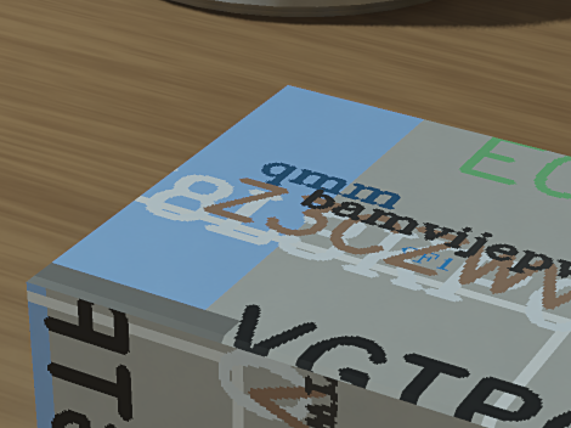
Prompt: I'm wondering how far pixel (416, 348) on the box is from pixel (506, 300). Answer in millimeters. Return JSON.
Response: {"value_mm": 17}

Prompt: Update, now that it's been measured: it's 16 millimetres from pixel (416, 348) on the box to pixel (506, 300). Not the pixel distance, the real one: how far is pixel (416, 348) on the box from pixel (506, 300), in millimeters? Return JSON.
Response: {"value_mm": 16}

